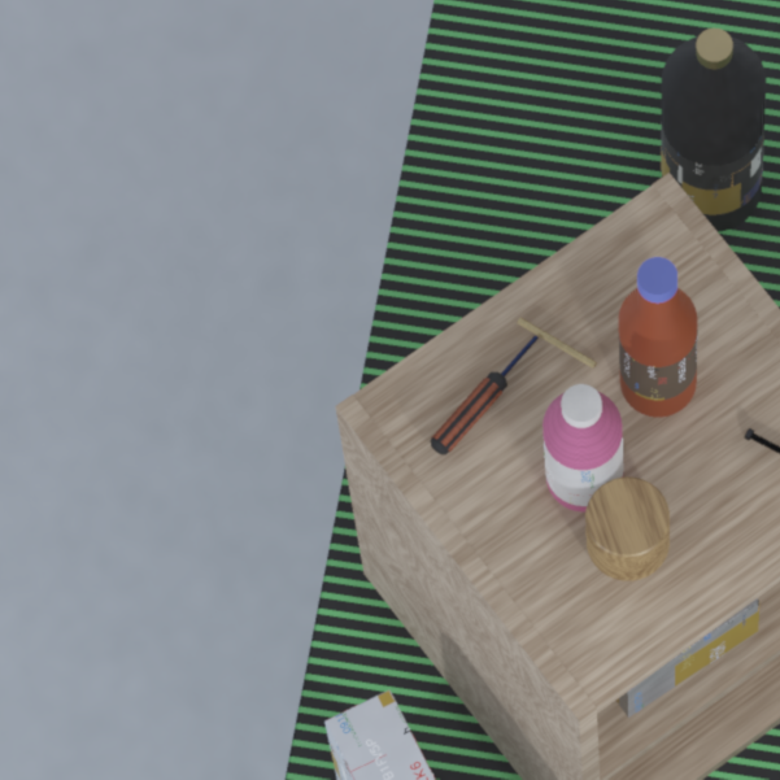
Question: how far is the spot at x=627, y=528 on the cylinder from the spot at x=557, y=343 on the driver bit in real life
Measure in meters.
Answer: around 0.19 m

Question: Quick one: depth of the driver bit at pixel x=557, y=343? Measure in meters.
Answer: around 4.3 m

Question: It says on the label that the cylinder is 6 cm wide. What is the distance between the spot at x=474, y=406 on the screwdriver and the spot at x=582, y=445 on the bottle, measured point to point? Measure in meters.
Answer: around 0.15 m

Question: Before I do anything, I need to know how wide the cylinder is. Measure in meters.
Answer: 0.06 m

